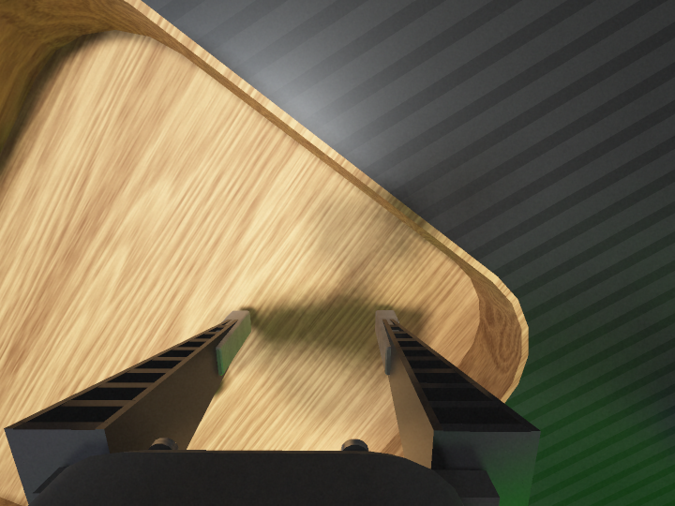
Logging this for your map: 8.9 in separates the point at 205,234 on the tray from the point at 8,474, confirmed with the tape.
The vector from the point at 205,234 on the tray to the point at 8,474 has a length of 8.9 in.
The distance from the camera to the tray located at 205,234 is 6.4 in.
